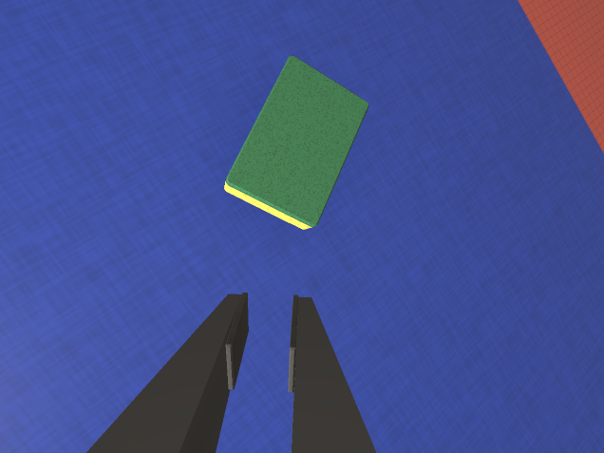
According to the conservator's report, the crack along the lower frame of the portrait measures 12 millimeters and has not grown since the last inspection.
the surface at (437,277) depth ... 237 millimeters
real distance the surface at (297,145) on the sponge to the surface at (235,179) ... 43 millimeters
